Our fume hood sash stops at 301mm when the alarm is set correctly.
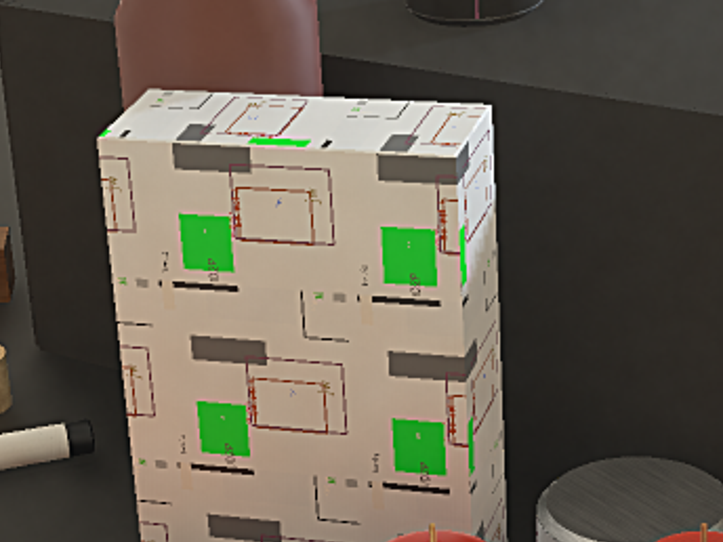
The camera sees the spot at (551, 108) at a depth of 1040mm.
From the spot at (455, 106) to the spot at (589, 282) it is 134mm.
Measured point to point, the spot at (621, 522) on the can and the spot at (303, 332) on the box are 159mm apart.
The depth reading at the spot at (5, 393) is 1211mm.
